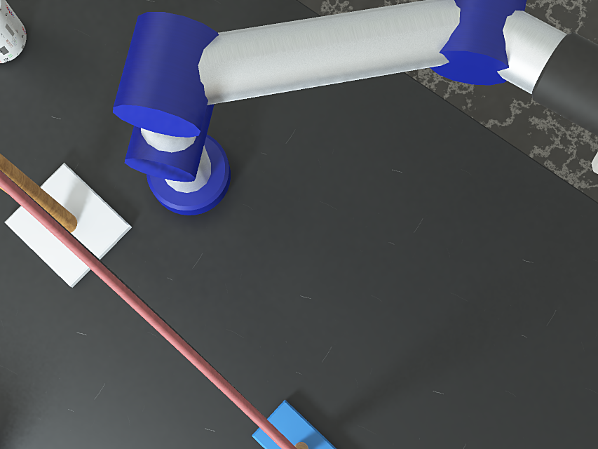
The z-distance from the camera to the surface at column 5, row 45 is 111.2 centimetres.
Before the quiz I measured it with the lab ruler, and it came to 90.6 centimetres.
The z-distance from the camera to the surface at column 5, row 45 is 90.6 centimetres.
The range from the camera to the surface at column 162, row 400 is 87.9 centimetres.
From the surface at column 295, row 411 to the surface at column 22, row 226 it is 30.8 centimetres.
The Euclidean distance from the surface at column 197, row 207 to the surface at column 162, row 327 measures 22.7 centimetres.
